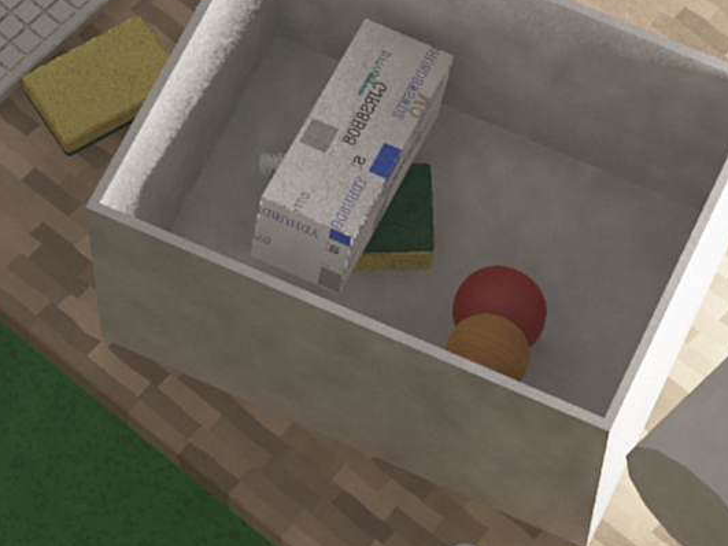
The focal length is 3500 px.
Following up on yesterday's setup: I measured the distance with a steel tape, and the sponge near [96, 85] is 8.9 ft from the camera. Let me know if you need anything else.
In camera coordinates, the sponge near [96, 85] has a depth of 8.9 ft.
